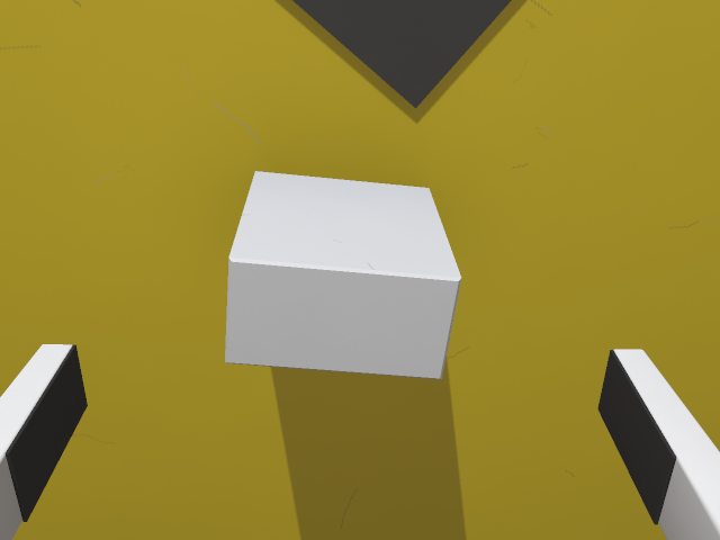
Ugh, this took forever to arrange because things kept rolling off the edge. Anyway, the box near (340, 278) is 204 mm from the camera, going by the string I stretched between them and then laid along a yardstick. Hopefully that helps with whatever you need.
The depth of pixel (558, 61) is 257 mm.
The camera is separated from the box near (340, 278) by 204 mm.
